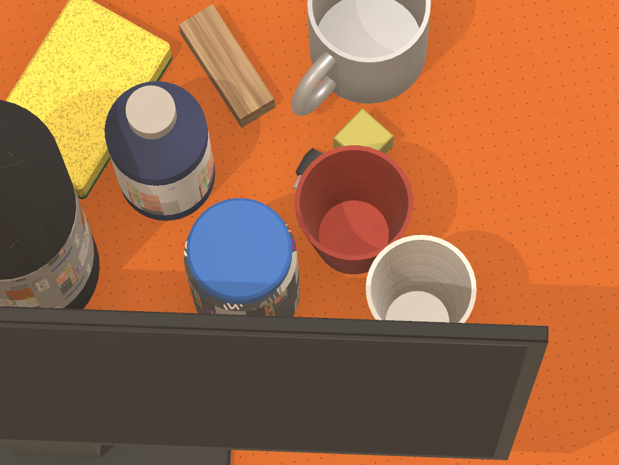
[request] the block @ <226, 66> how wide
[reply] 0.03 m.
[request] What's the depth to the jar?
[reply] 1.64 m.
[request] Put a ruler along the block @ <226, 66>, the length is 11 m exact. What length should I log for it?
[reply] 11 m can't be right. It looks like about 0.08 m.
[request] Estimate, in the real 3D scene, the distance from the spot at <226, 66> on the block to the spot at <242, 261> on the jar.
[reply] 0.19 m.
